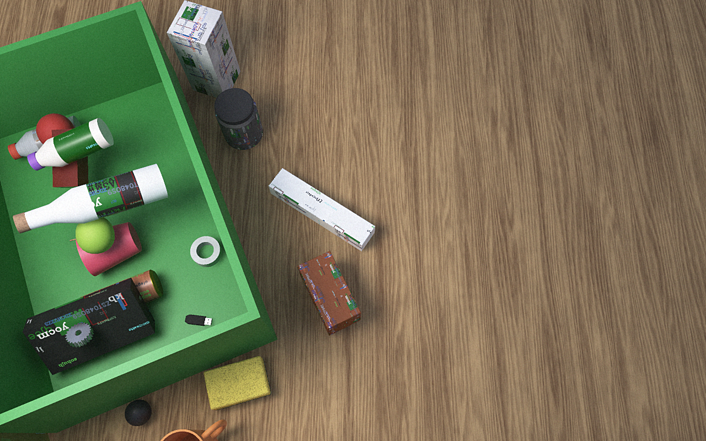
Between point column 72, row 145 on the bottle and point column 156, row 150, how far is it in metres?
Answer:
0.203 m
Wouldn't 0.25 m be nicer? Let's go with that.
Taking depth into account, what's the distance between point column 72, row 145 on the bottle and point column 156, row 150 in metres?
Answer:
0.203 m
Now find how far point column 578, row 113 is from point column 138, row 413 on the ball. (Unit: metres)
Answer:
1.001 m
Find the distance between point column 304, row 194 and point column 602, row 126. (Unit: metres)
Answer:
0.617 m
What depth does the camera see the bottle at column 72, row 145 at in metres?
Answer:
1.012 m
